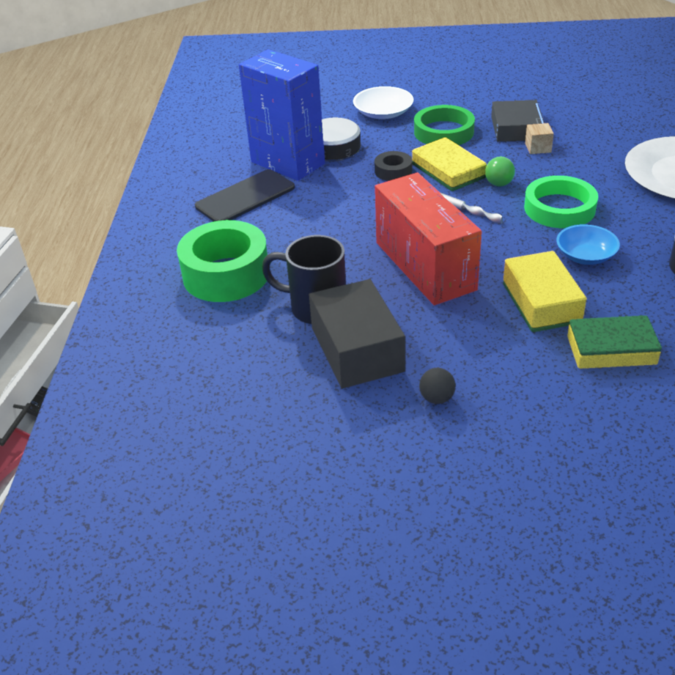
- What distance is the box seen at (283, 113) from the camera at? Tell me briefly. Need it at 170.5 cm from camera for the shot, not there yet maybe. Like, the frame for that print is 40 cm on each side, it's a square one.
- I'd say 128.4 cm.
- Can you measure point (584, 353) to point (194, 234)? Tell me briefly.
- It's about 51.9 cm.
